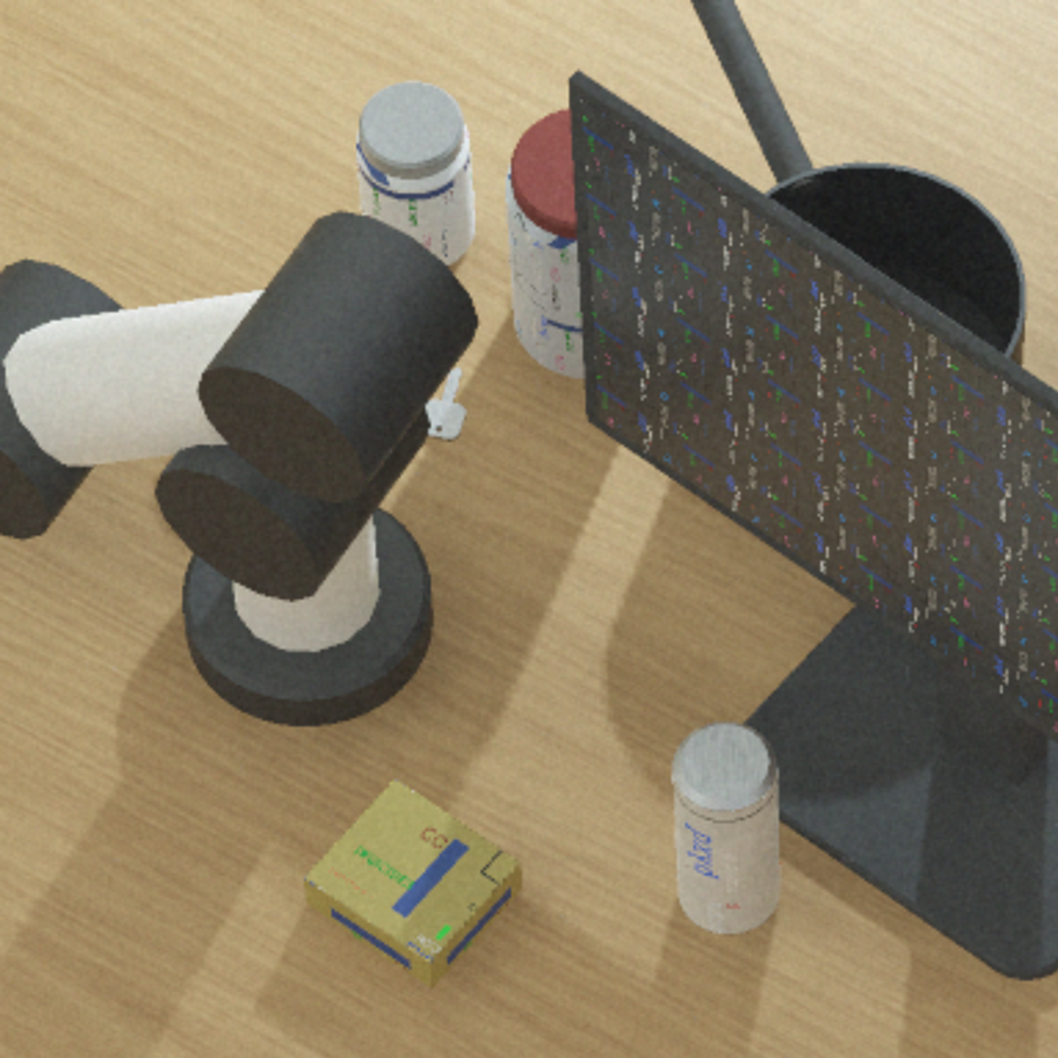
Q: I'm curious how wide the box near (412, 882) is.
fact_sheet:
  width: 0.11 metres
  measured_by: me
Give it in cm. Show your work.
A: True size = 11.0 cm (as stated)
Answer: 11.0 cm
